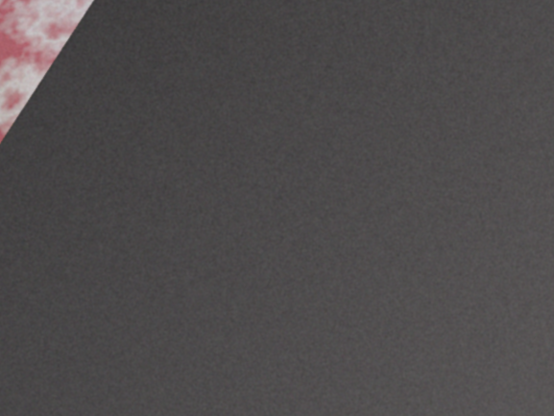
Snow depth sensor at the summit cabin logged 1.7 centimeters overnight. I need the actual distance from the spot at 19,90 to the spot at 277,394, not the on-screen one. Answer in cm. 15 centimeters
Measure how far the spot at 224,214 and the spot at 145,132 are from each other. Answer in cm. 2.8 centimeters
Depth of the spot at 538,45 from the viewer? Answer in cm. 37 centimeters
